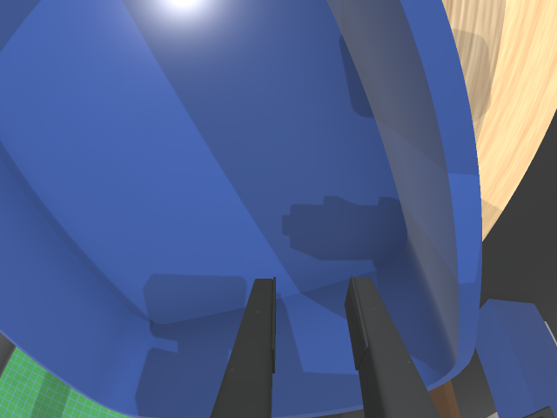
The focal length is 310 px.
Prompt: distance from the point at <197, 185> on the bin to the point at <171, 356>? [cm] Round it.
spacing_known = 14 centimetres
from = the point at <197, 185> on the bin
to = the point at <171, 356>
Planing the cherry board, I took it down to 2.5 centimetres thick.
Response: 14

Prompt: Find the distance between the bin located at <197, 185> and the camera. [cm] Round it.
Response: 16

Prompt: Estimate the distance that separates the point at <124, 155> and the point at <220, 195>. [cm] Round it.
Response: 6

